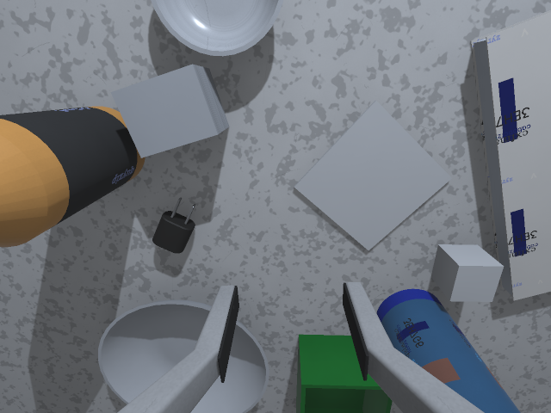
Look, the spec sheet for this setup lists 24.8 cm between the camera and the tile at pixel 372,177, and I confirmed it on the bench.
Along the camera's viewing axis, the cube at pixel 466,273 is 24.3 cm out.
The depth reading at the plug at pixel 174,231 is 25.4 cm.
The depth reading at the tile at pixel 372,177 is 24.8 cm.
